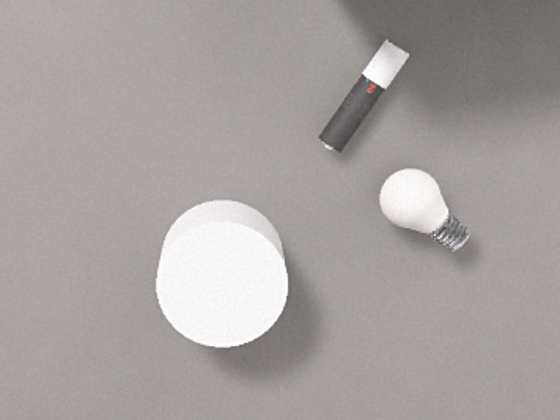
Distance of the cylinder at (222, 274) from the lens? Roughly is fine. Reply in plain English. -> Relative to the camera, the cylinder at (222, 274) sits at a depth of 0.41 meters.
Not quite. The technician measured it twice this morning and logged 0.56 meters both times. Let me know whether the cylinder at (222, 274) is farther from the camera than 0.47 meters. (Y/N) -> Y
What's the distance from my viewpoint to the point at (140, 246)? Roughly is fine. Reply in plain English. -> The range from the camera to the point at (140, 246) is 0.6 meters.
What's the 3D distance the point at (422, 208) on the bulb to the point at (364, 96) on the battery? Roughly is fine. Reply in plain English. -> In the real scene, the point at (422, 208) on the bulb and the point at (364, 96) on the battery are separated by 0.06 meters, point to point.
